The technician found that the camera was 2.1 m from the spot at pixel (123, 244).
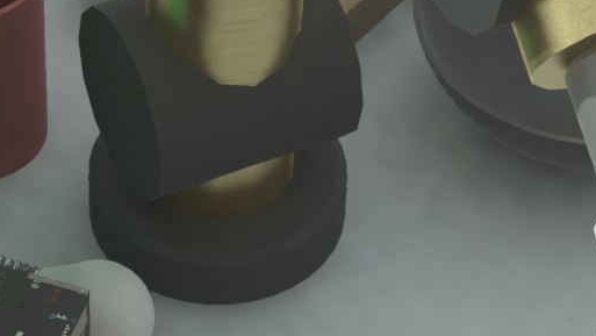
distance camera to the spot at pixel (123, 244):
2.1 m
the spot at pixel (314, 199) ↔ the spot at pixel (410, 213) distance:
0.08 m
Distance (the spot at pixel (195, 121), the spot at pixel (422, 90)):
0.27 m
